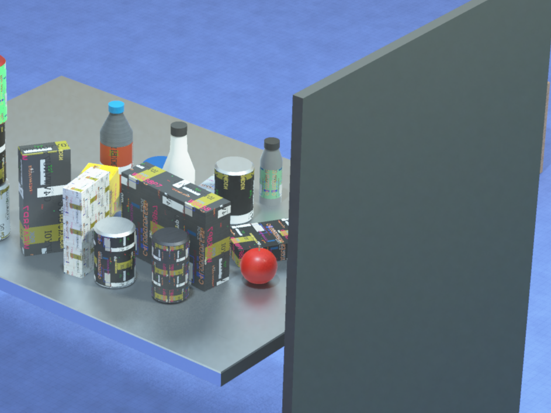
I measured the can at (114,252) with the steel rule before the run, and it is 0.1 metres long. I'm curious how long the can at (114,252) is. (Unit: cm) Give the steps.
Physical size: about 10.0 cm (your figure)
No estimate is needed, so the answer is 10.0 cm.
